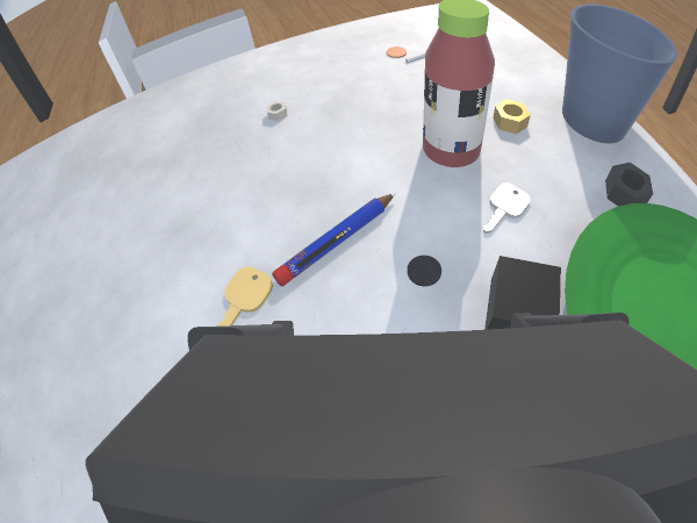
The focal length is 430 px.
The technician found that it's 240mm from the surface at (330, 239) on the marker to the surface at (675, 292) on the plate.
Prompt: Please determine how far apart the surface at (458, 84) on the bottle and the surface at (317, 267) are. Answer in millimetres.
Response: 149mm

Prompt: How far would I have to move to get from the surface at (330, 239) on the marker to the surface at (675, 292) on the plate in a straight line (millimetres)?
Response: 240mm

